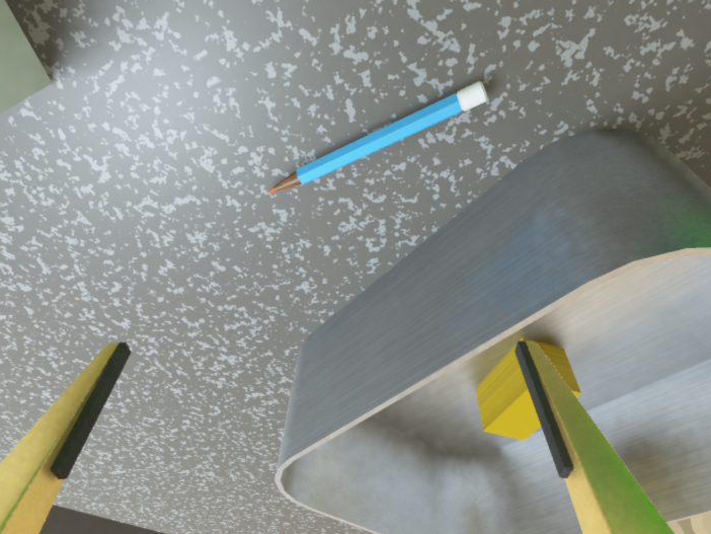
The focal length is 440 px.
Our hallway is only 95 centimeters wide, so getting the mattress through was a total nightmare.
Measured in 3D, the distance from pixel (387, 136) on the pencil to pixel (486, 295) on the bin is 8.4 centimeters.
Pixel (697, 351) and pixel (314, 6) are 31.4 centimeters apart.
